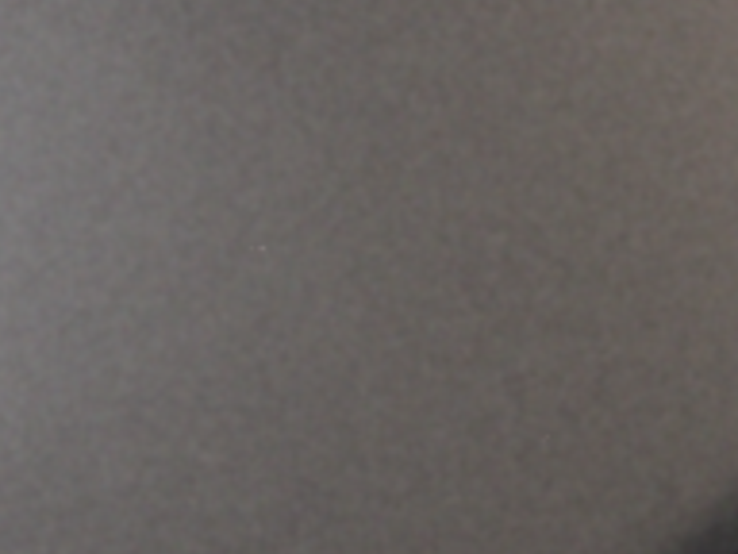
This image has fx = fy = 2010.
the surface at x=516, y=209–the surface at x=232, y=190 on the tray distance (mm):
42
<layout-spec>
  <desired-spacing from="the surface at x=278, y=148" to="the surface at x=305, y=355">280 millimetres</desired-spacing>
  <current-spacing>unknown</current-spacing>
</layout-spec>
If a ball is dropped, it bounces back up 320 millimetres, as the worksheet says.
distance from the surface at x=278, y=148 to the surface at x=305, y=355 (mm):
33
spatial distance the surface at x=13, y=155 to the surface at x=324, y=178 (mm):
45
